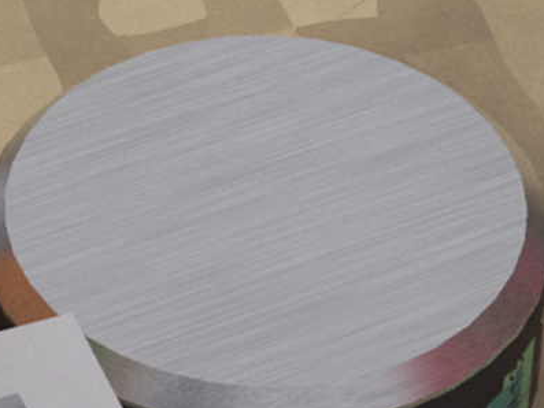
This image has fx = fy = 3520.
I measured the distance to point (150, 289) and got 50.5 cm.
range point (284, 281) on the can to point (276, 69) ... 4.7 cm
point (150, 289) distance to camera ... 50.5 cm
